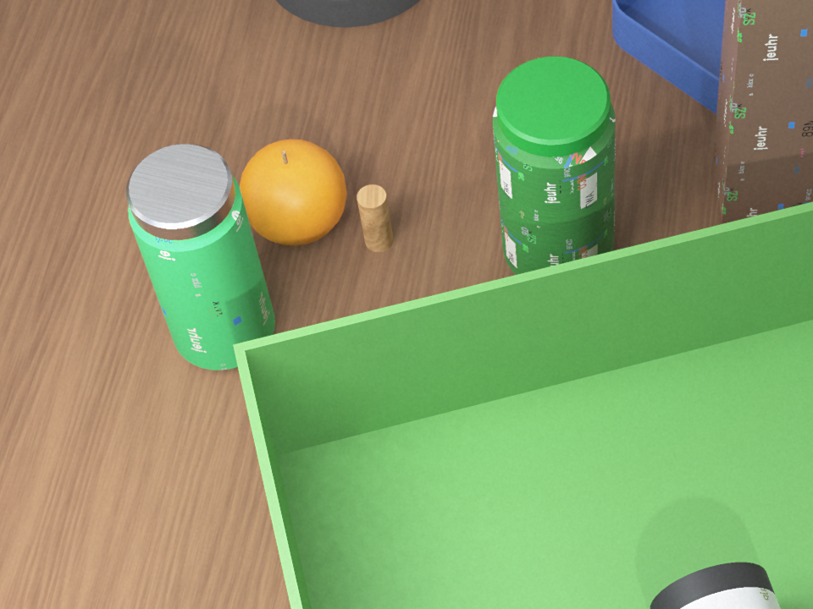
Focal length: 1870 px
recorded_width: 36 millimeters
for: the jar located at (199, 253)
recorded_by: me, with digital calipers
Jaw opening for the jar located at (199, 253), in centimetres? 3.6 centimeters
